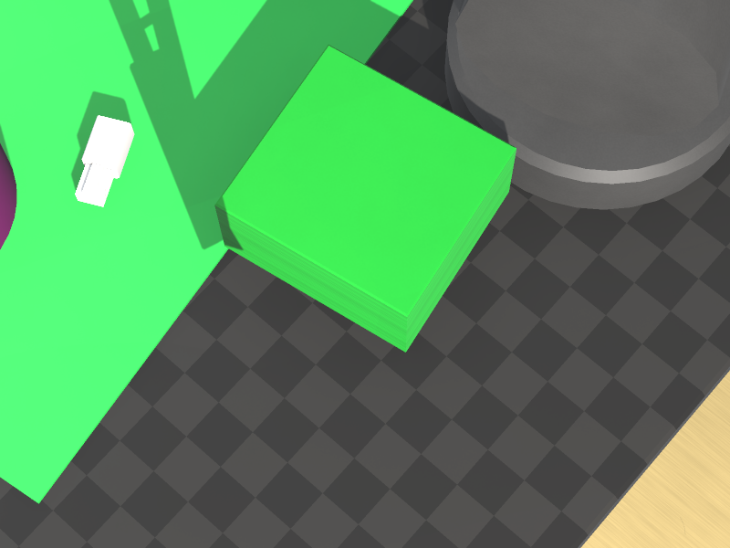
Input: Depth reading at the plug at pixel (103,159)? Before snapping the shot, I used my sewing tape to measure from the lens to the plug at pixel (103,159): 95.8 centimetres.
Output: No need to estimate: it's 95.8 centimetres.
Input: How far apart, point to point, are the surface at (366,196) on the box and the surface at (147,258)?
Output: I get 14.2 centimetres.
